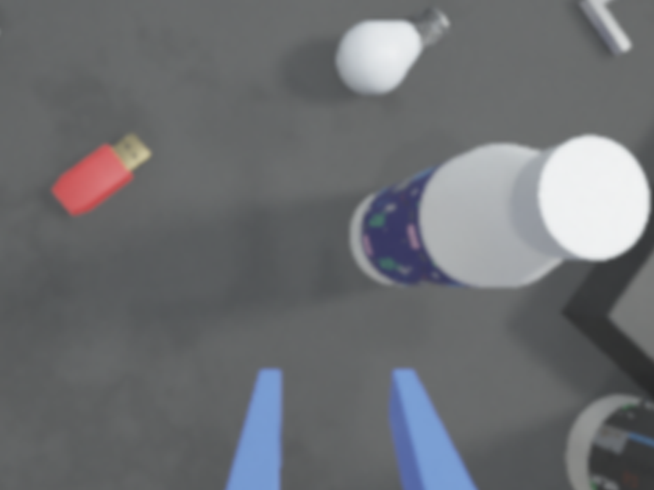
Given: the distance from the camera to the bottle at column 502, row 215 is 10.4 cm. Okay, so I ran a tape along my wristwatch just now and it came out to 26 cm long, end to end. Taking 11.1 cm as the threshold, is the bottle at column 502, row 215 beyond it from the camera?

No

